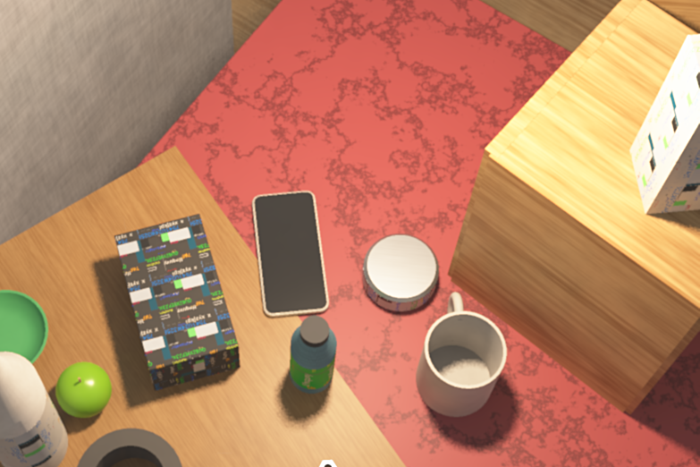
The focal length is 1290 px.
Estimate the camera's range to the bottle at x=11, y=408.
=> roughly 1.2 m
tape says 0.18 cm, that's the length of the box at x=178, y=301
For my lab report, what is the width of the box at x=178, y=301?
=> roughly 0.1 m
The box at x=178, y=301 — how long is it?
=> 0.18 cm can't be right. It looks like about 0.18 m.
